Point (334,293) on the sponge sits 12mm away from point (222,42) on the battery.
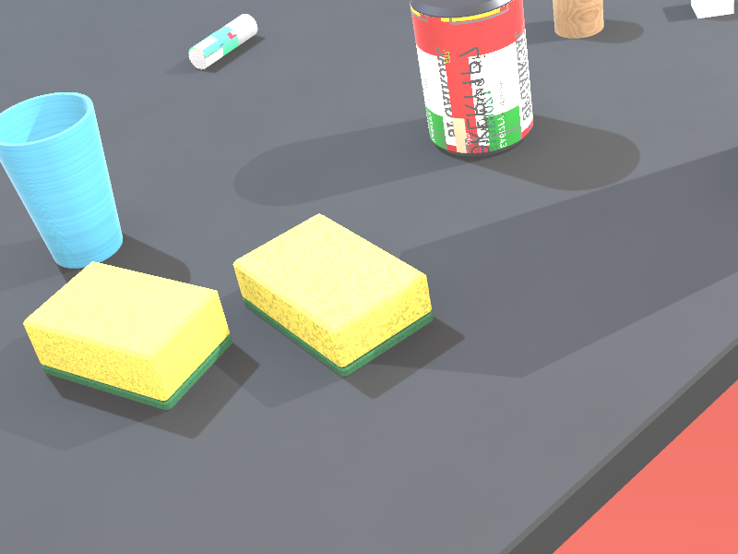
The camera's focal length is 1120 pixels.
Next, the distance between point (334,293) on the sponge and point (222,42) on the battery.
That 12mm doesn't fit this picture. I'd estimate 425mm.
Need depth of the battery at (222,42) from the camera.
975mm
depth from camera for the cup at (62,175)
701mm
